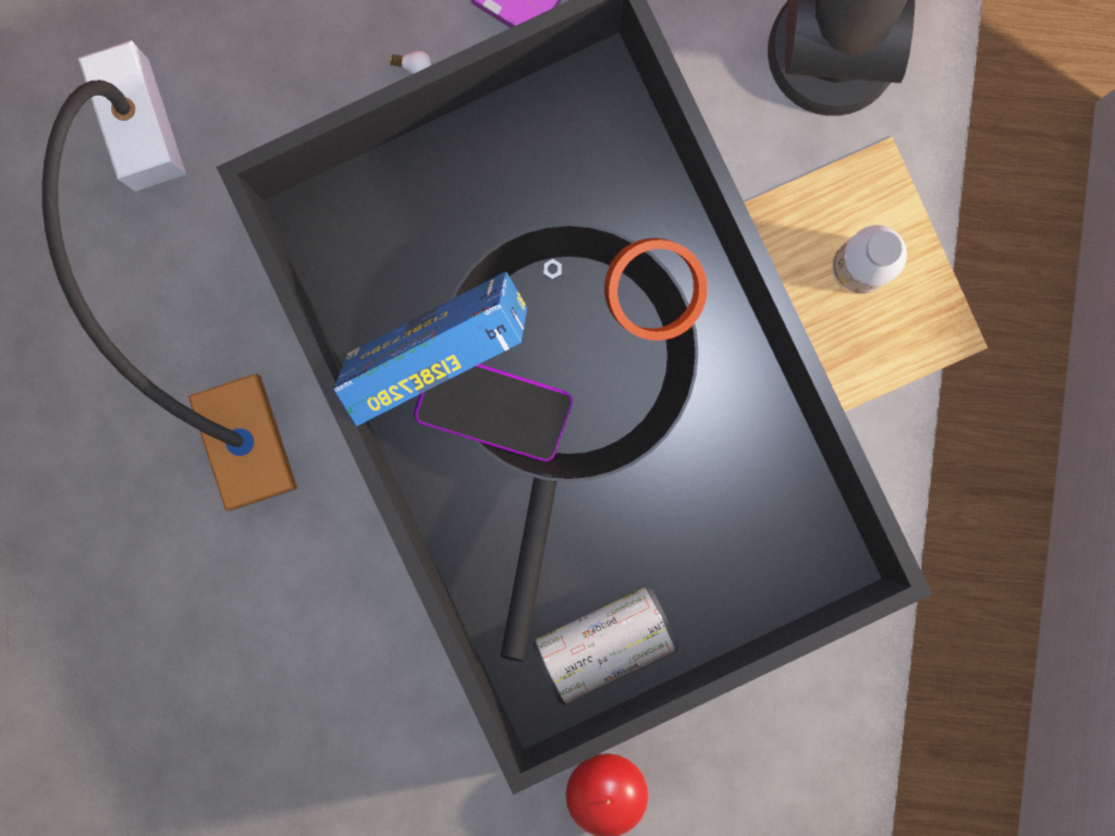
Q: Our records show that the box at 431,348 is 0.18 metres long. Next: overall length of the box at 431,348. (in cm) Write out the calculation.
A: Real span ≈ 18.0 cm (as stated)
Answer: 18.0 cm
